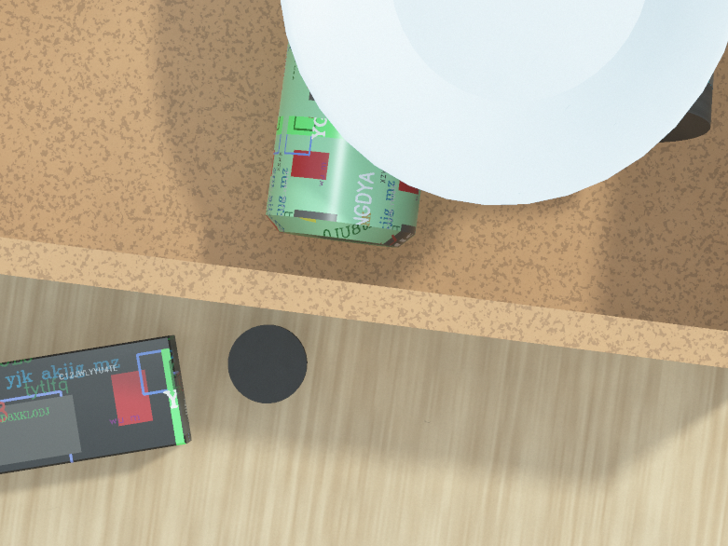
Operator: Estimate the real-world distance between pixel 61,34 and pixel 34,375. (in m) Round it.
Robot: Around 0.15 m, point to point.
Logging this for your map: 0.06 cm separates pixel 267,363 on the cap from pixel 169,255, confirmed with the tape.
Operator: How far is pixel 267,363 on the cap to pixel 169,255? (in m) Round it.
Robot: It looks closer to 0.06 m, so I'd double-check that 0.06 cm.
